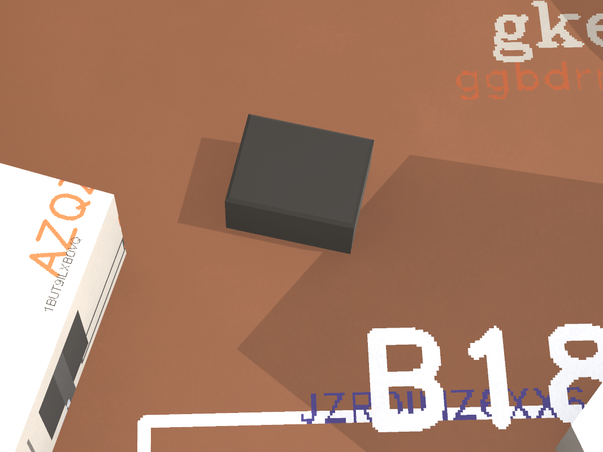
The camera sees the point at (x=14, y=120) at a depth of 0.398 m.
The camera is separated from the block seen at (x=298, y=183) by 0.372 m.
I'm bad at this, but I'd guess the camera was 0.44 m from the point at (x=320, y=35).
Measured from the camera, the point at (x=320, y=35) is 0.412 m away.
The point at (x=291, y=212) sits 0.369 m from the camera.
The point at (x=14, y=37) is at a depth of 0.409 m.
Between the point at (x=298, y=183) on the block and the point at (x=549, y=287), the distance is 0.073 m.
